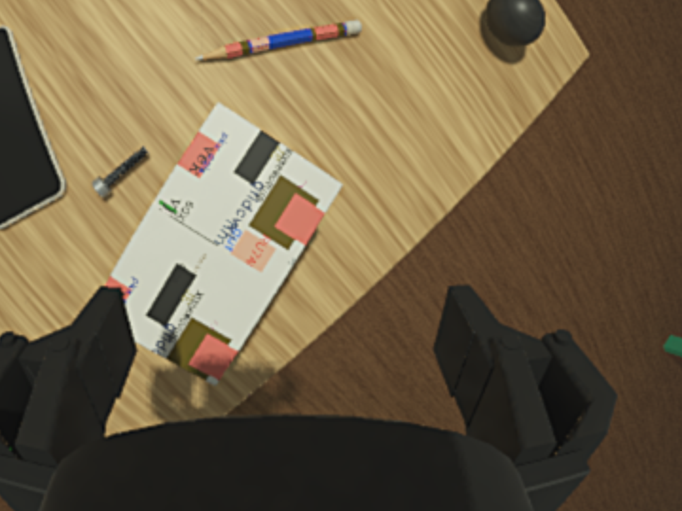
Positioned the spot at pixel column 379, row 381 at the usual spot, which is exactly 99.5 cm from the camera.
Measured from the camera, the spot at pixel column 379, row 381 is 99.5 cm away.
